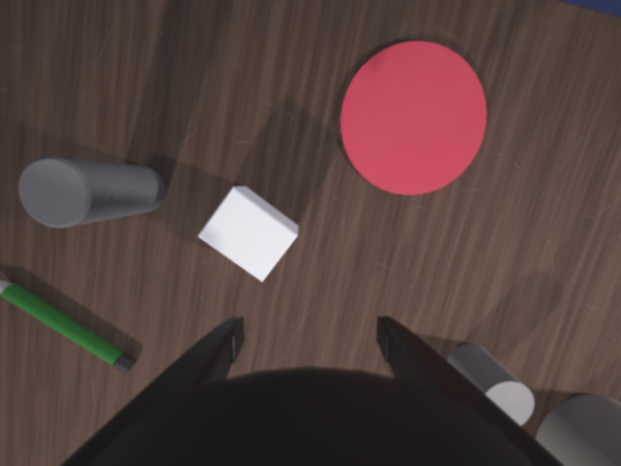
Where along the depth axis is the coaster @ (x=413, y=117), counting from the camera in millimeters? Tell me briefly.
208 millimetres.

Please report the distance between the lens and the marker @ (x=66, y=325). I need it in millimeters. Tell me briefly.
The marker @ (x=66, y=325) sits about 219 millimetres away.

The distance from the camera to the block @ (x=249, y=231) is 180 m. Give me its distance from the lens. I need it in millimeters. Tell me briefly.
I think there's been a mix-up: it looks like 180 millimetres, not 180 m.

